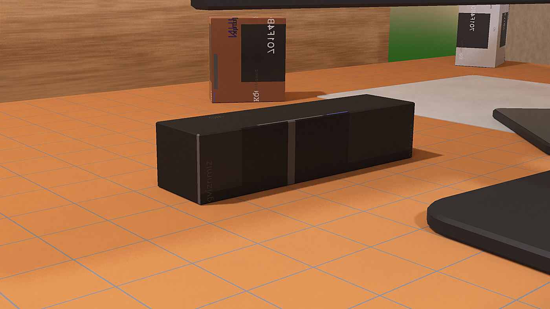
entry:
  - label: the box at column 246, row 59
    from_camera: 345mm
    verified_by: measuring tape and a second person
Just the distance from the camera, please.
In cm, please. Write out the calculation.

Distance from the camera = 34.5 cm, as given
Answer: 34.5 cm
